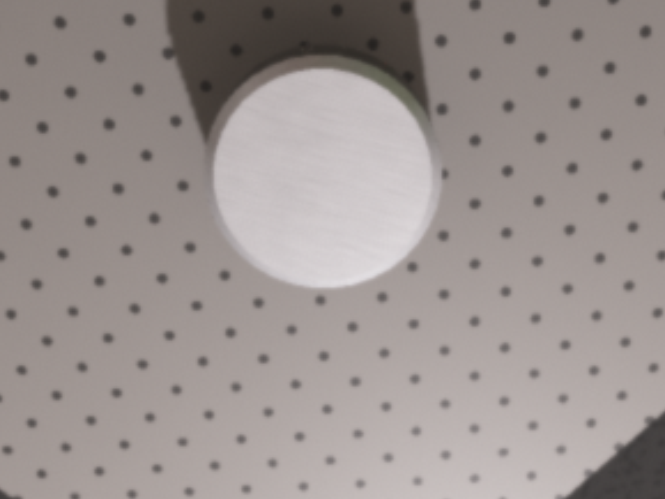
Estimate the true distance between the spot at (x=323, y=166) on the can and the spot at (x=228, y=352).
10.3 cm
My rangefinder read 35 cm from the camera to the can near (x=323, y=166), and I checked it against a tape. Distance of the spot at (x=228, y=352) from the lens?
41.2 cm
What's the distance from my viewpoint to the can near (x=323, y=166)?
35 cm
